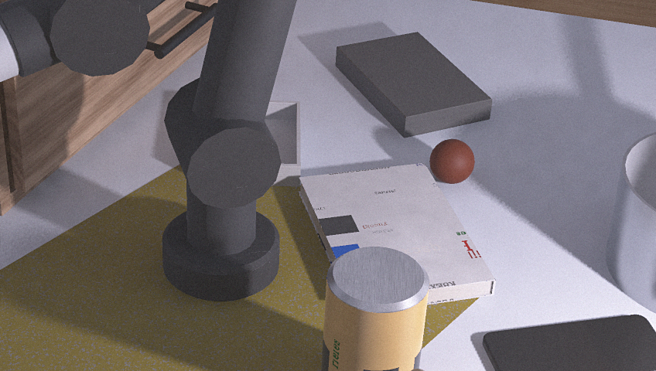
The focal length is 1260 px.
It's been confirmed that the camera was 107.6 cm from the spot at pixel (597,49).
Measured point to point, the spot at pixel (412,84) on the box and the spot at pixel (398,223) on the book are 17.7 cm apart.
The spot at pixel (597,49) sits 107.6 cm from the camera.
